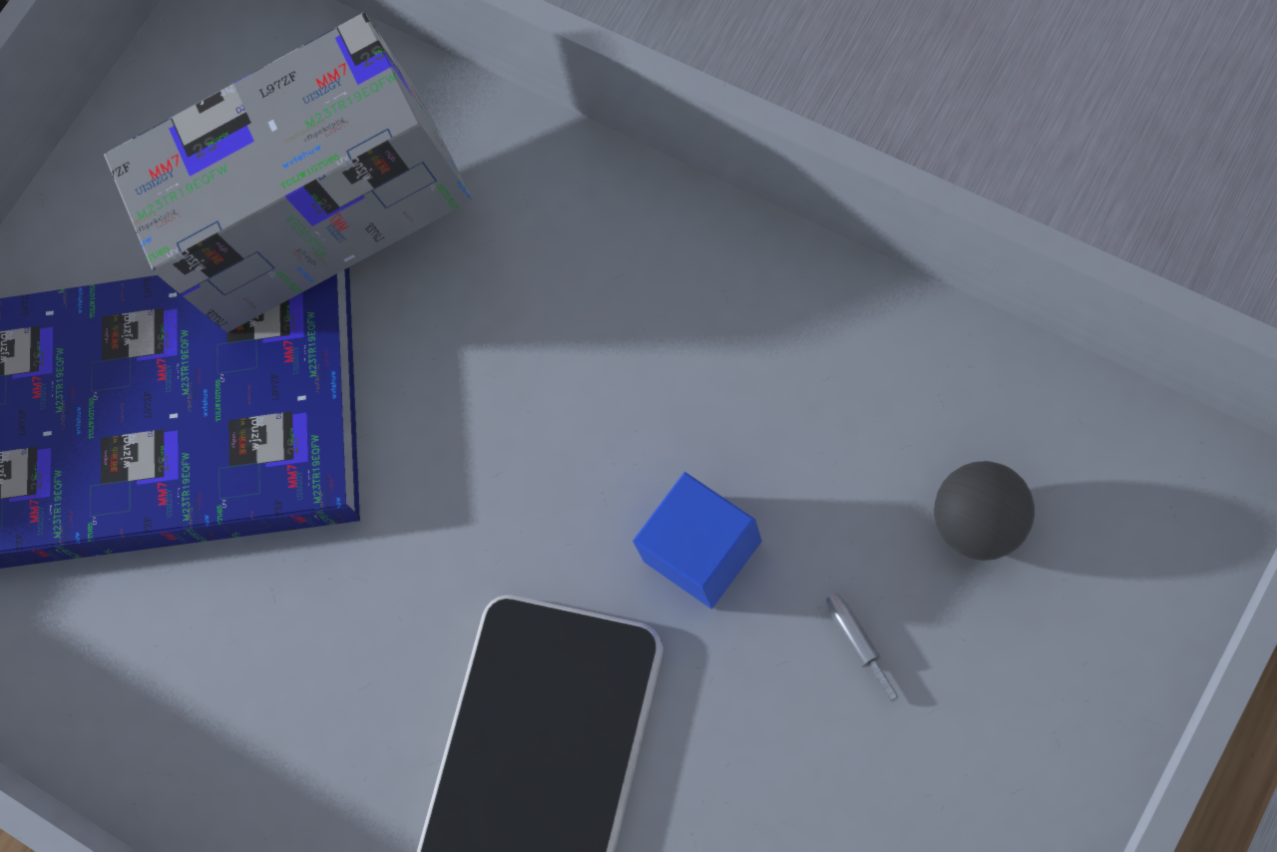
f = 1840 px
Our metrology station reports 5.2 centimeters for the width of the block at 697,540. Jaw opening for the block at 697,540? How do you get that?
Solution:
Real size ≈ 5.2 cm (your figure)
There's nothing to calculate: the width is 5.2 cm.
